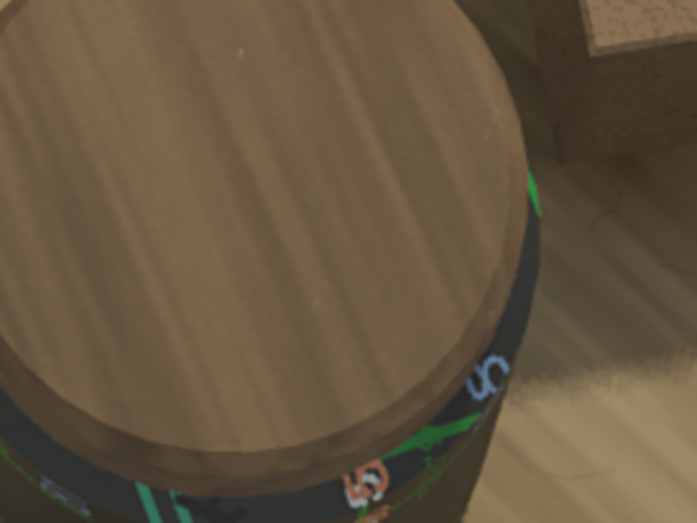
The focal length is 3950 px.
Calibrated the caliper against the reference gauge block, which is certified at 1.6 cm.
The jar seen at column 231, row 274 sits 39.6 cm from the camera.
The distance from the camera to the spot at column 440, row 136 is 40.1 cm.
